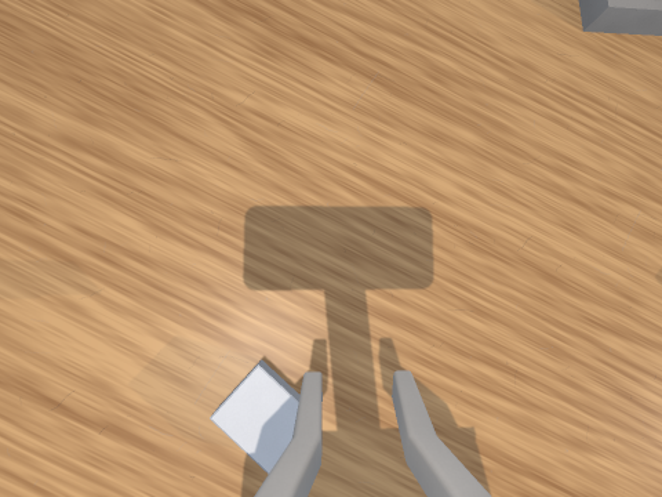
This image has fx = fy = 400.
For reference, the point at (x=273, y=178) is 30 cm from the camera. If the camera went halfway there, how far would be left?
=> 15 cm
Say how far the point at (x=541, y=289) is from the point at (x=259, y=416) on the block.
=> ~22.7 cm
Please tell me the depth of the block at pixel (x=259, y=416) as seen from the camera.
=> ~24.3 cm
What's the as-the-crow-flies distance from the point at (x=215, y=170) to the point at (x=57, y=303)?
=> ~13.9 cm
